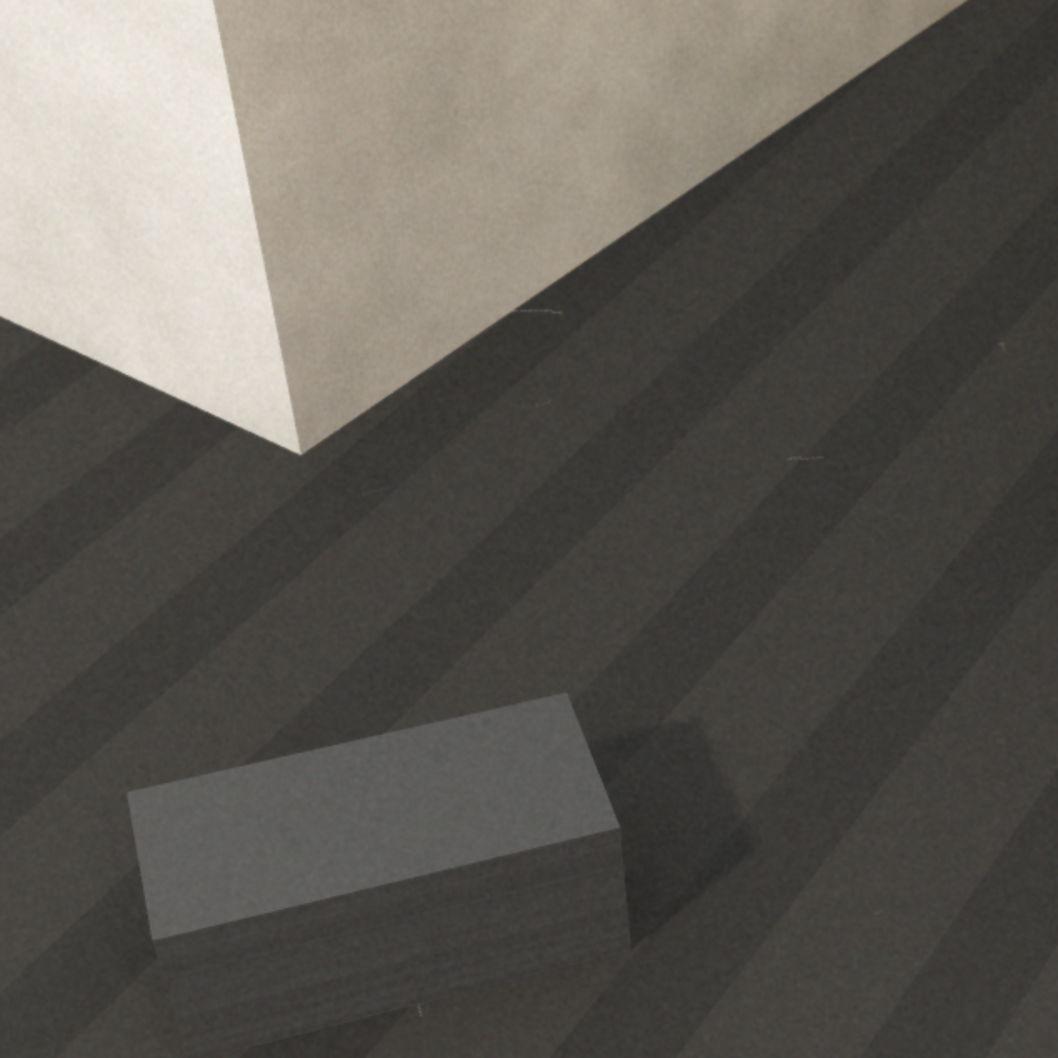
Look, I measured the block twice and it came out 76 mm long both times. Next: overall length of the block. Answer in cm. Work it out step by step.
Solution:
Real span = 7.6 cm (given)
Answer: 7.6 cm
